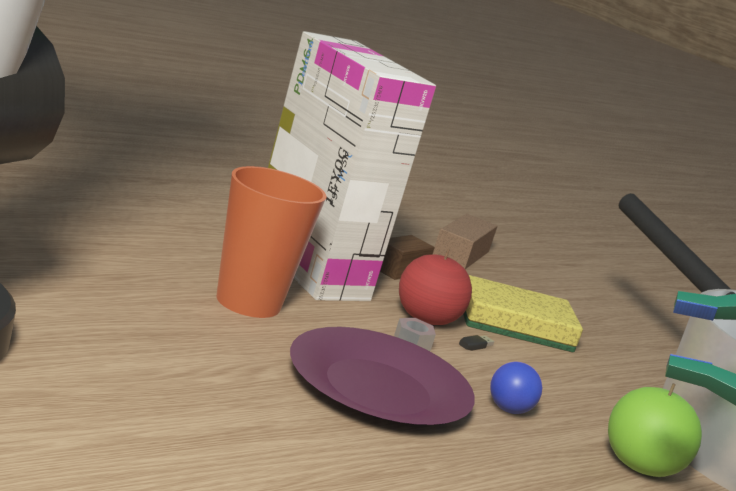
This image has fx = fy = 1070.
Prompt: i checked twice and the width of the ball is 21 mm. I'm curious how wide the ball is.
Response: 21 mm

